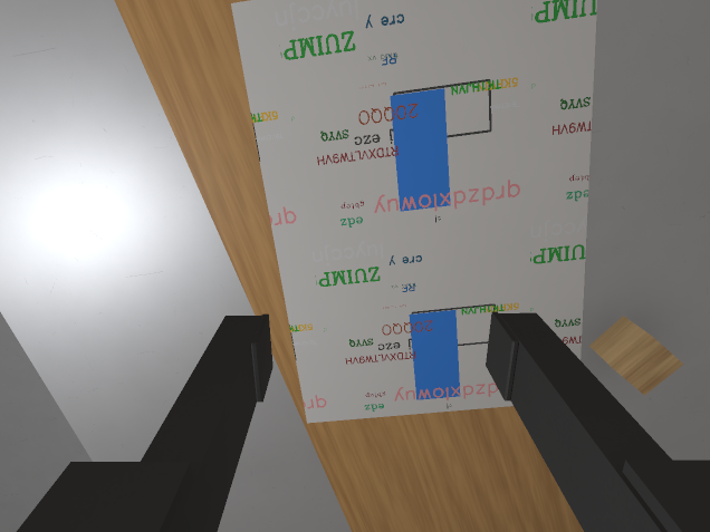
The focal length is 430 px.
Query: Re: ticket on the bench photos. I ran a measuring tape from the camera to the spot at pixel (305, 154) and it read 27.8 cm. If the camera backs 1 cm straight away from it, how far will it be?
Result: It works out to 28.8 cm.
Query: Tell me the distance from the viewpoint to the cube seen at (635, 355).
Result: The depth is 28.7 cm.
